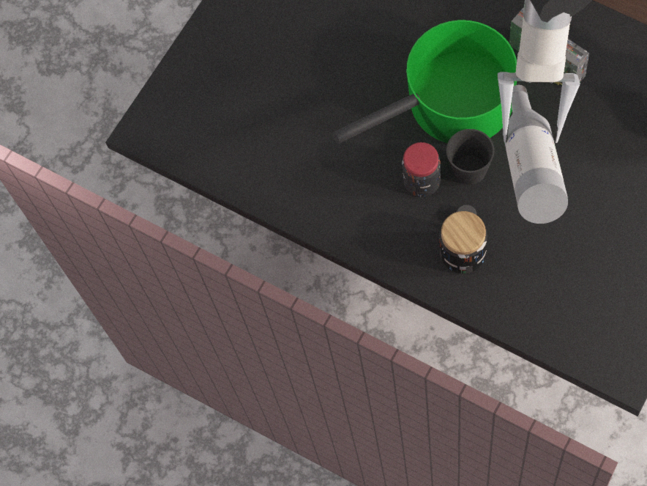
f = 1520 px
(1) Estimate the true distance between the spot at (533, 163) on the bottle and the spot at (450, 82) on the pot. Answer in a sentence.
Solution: A string stretched from the spot at (533, 163) on the bottle to the spot at (450, 82) on the pot would measure 0.59 metres.
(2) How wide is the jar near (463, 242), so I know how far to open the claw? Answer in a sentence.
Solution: In reality, the jar near (463, 242) is 0.08 metres wide.
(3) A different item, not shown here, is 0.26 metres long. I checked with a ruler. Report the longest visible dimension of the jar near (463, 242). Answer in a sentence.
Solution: The true length of the jar near (463, 242), not its pixel size, is 0.11 metres.
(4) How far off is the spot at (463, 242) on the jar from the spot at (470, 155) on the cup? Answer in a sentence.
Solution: In the real scene, the spot at (470, 155) on the cup and the spot at (463, 242) on the jar are separated by 0.23 metres, point to point.
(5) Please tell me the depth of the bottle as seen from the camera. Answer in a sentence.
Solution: The distance between the lens and the bottle is 2.3 metres.
